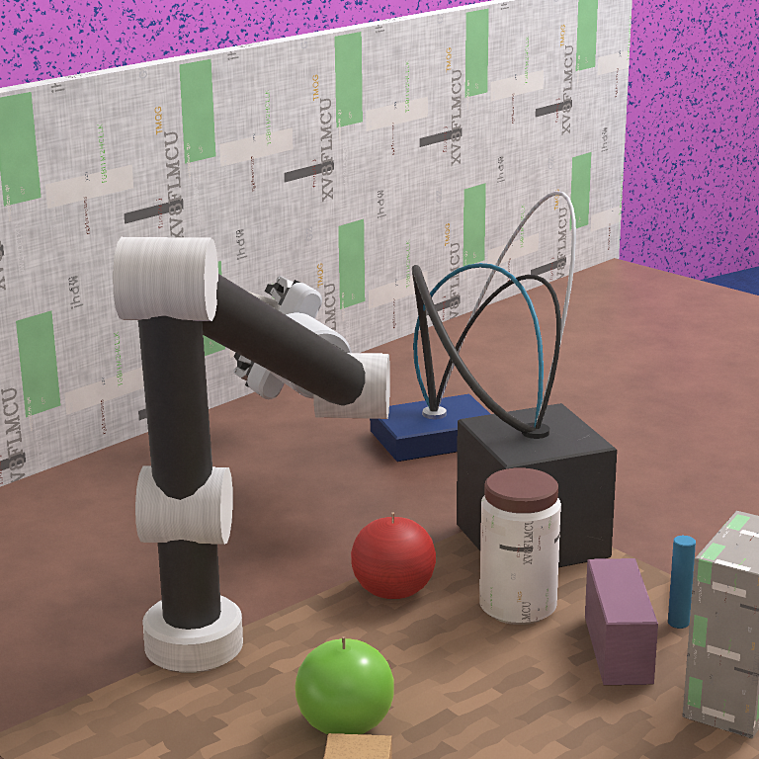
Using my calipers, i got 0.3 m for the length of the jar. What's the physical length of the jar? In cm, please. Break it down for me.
True size = 30.0 cm (your figure)
Answer: 30.0 cm
